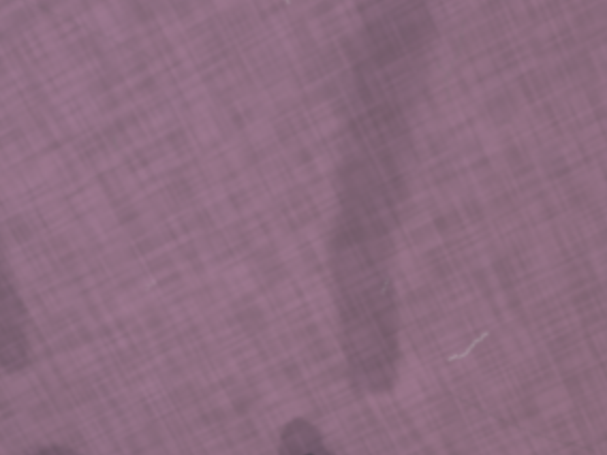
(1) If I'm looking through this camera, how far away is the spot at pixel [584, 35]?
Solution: Approximately 174 mm.
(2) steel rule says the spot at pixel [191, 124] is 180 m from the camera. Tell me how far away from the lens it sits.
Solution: That 180 m doesn't fit this picture. I'd estimate 176 mm.
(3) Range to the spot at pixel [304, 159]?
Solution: Approximately 177 mm.
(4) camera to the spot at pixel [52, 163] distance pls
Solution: Approximately 177 mm.
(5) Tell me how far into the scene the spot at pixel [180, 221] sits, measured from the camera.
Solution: Approximately 179 mm.
